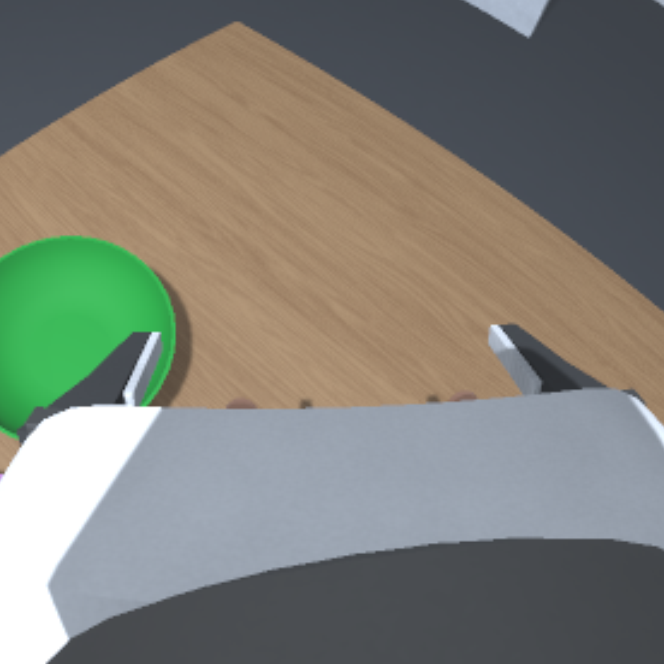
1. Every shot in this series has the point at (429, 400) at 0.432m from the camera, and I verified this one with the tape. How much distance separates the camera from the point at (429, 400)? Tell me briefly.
Relative to the camera, the point at (429, 400) sits at a depth of 0.432m.
